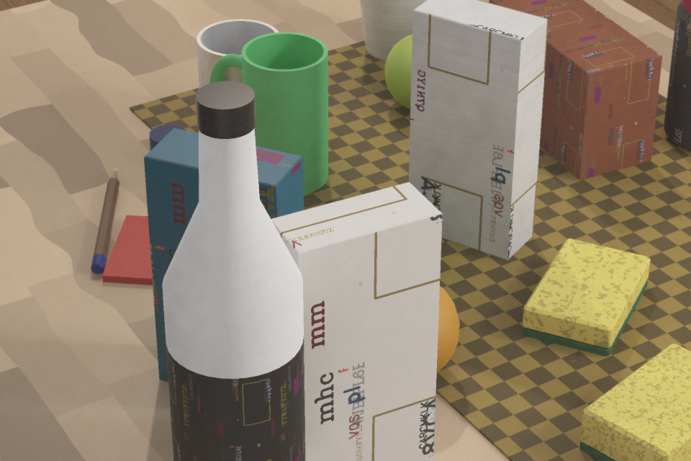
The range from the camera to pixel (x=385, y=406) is 107.6 centimeters.
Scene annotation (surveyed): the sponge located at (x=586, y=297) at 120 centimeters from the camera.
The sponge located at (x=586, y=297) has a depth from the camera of 120 centimeters.
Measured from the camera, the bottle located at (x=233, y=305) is 90.6 centimeters away.
